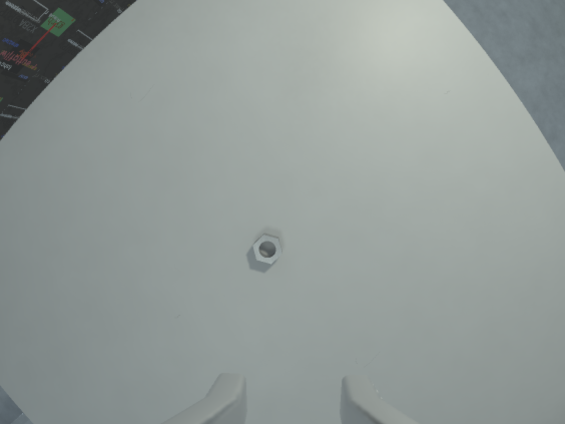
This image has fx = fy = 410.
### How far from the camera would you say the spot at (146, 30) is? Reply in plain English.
The depth at the spot at (146, 30) is 39 cm.

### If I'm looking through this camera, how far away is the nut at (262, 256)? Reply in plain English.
The distance from the camera to the nut at (262, 256) is 39 cm.

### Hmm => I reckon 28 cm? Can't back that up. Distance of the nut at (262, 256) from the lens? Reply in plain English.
Along the camera's viewing axis, the nut at (262, 256) is 39 cm out.

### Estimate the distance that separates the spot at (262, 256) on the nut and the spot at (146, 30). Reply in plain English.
The 3D distance between the spot at (262, 256) on the nut and the spot at (146, 30) comes to 27 cm.

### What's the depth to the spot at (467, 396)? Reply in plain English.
The spot at (467, 396) has a depth from the camera of 42 cm.

